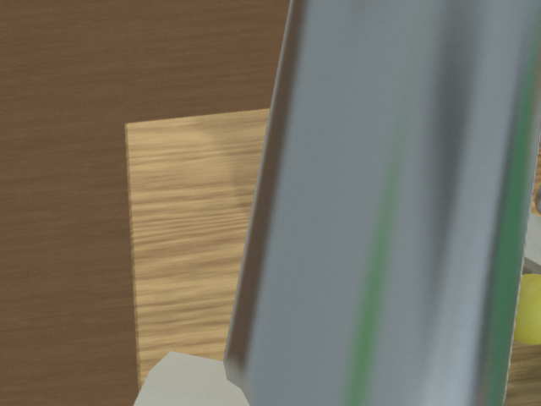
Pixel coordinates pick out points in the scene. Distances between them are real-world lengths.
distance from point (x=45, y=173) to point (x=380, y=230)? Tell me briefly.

Just about 1699mm.

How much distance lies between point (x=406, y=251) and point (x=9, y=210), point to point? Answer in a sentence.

I get 1672mm.

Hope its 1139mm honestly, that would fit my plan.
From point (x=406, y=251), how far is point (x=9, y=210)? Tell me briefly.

About 1672mm apart.

